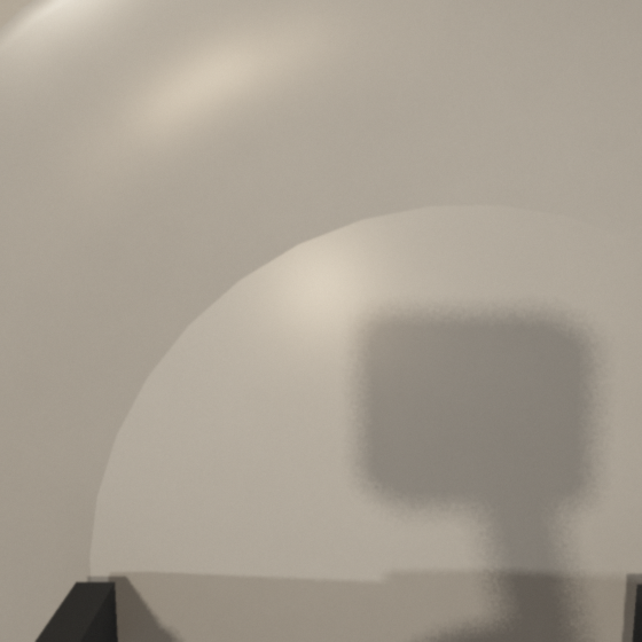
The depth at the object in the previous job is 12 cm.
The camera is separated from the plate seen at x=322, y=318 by 12 cm.
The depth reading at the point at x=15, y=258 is 11 cm.
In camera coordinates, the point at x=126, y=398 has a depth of 12 cm.
